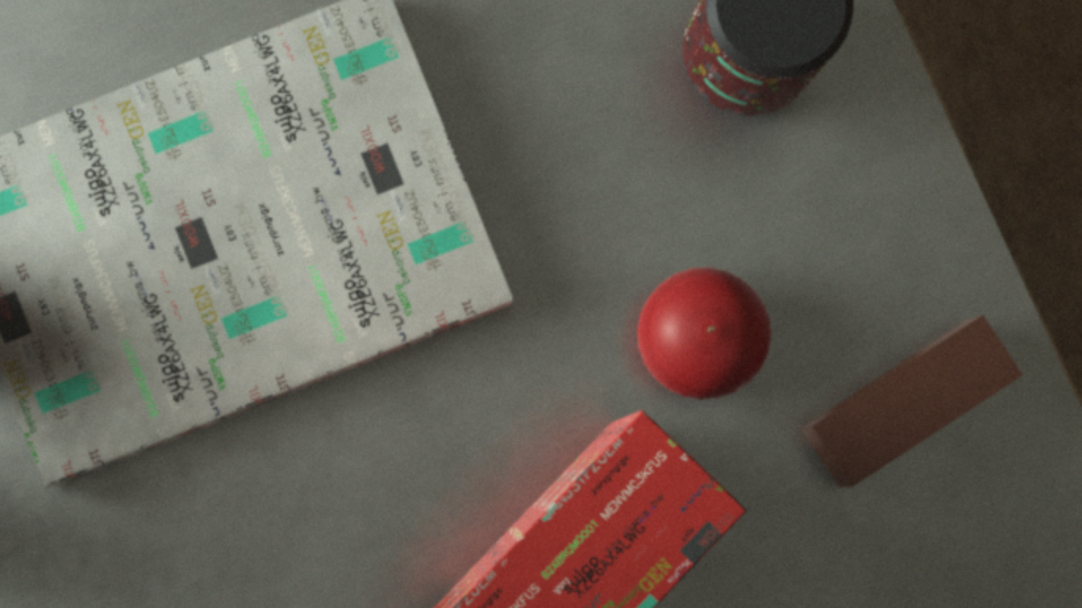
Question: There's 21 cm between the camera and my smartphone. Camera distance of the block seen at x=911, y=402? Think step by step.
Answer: Actual size ≈ 10.1 cm
Opposite edges: (823, 460), (1000, 343)
Size in the image = √((1000 - 823)² + (460 - 343)²) = 212 px
Focal length ≈ 2480 px
Distance from the camera = focal length · actual size / size in the image = 2480 · 10.1 / 212 = 118.2 cm
